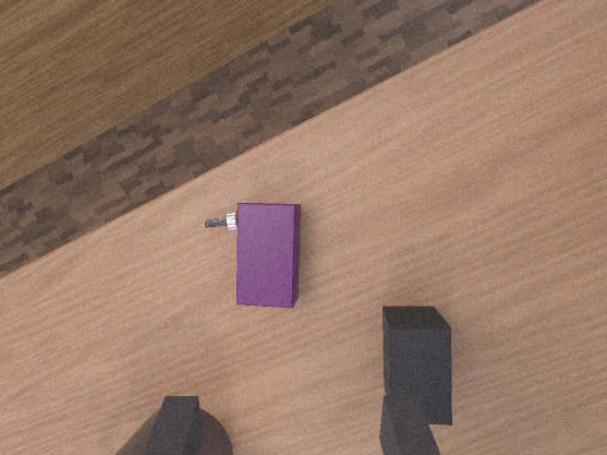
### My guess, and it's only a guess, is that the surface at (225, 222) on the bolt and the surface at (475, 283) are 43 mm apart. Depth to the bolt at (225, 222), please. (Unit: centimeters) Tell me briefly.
27.5 centimetres or so.

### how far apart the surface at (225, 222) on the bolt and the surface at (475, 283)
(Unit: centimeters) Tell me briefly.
About 17 centimetres apart.

